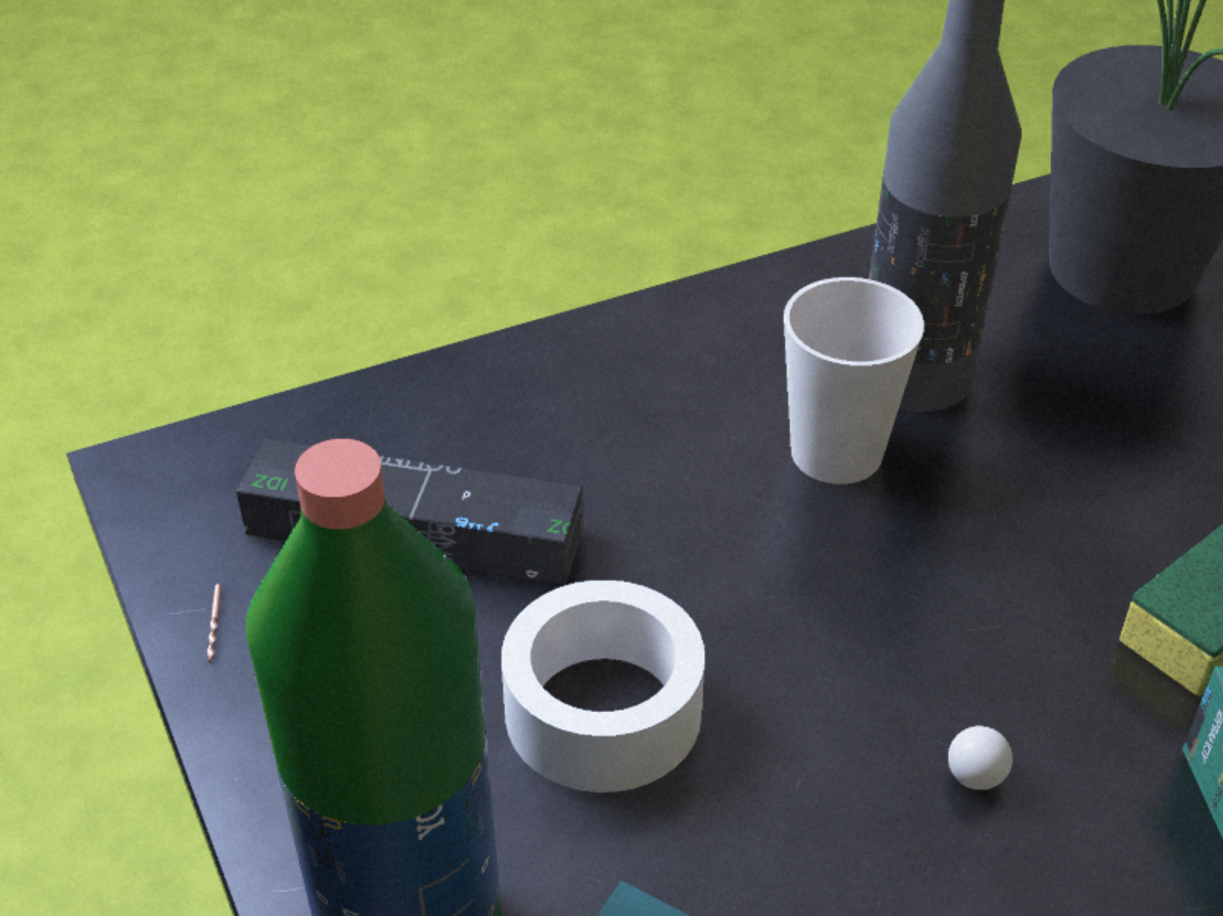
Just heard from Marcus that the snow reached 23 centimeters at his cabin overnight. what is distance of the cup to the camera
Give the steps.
True span ≈ 7.0 cm
Endpoints: (787, 361), (900, 398)
Span in the image = √((900 - 787)² + (398 - 361)²) = 119 px
Focal length ≈ 1720 px
Distance from the camera = focal length · true span / span in the image = 1720 · 7.0 / 119 = 101.2 cm
